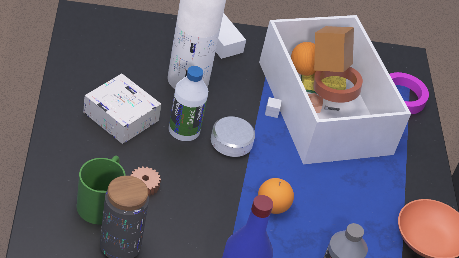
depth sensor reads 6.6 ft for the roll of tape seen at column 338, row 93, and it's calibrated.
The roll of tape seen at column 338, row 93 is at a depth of 6.6 ft.
